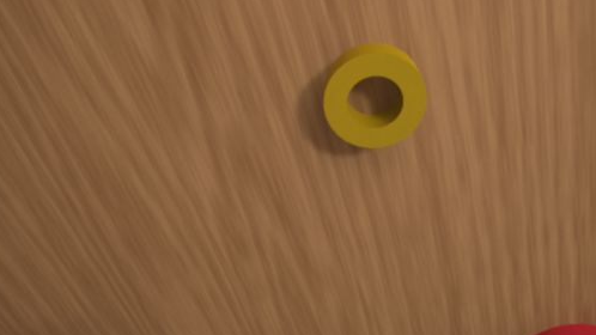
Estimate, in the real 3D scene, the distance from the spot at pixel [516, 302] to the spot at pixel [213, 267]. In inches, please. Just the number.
9.1

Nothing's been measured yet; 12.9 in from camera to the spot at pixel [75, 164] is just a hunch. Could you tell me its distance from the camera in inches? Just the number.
12.8

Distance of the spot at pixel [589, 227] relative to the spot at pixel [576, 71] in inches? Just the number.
4.7

